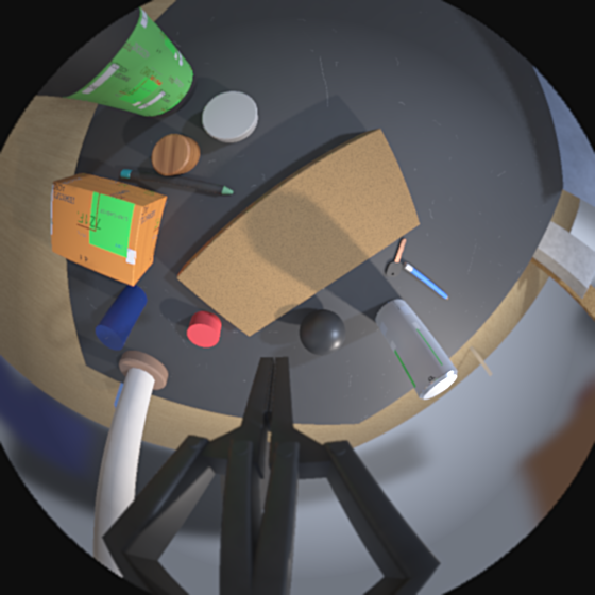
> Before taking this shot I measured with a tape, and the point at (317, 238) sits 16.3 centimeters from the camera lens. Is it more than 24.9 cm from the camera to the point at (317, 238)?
nope
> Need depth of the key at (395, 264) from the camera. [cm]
21.5
